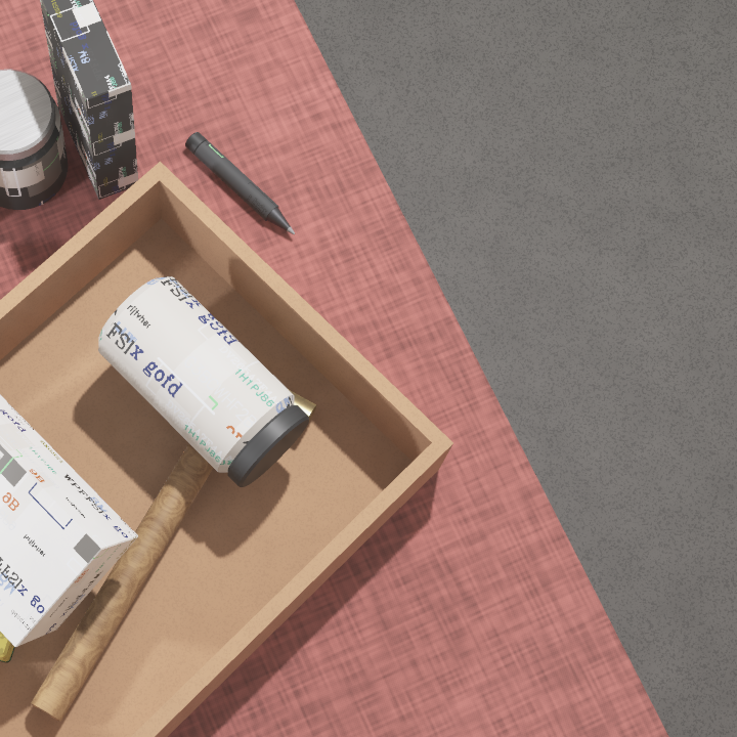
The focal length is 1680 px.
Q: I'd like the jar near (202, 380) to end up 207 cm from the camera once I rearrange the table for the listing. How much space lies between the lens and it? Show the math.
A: True size ≈ 15.5 cm
Edge pixels: (123, 301), (280, 458)
Size in pixels = √((280 − 123)² + (458 − 301)²) = 222 px
Distance from the camera = focal length × true size / size in pixels = 1680 × 15.5 / 222 = 117.3 cm
